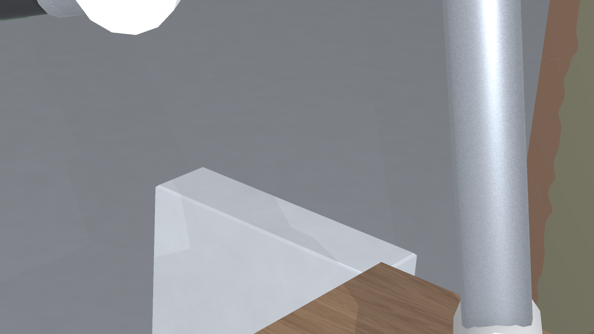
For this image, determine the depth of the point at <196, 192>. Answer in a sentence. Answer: The camera is separated from the point at <196, 192> by 86 in.
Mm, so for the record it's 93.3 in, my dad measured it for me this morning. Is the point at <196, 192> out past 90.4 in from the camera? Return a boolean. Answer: True
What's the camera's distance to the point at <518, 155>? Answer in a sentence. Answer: The camera is separated from the point at <518, 155> by 42.3 in.
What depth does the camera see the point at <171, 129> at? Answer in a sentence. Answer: Measured from the camera, the point at <171, 129> is 155.9 in away.
